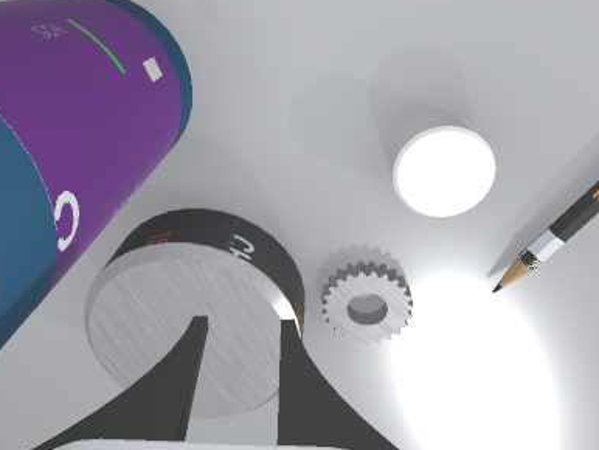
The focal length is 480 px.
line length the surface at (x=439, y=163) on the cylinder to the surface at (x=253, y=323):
8.6 cm
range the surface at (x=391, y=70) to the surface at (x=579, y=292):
12.1 cm
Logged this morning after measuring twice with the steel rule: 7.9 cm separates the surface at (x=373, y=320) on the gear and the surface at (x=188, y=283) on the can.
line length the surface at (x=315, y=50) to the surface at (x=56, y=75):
8.7 cm
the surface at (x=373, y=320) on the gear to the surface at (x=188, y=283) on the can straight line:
7.9 cm
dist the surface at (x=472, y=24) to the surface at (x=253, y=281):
10.7 cm
